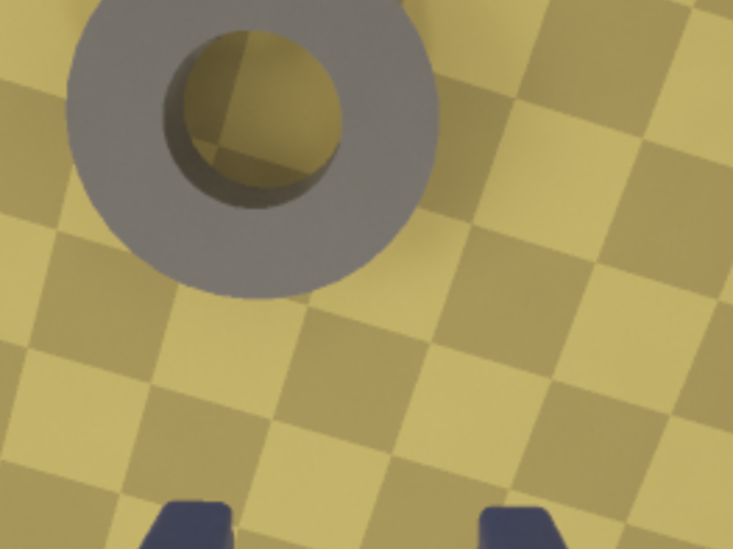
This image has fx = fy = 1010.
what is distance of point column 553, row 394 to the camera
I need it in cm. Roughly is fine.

21cm.

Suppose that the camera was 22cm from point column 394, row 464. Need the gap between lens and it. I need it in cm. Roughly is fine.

It's 22cm away.

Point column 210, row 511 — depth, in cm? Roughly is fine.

The camera is 8cm from point column 210, row 511.

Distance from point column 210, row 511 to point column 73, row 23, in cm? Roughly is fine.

It comes to 14cm.

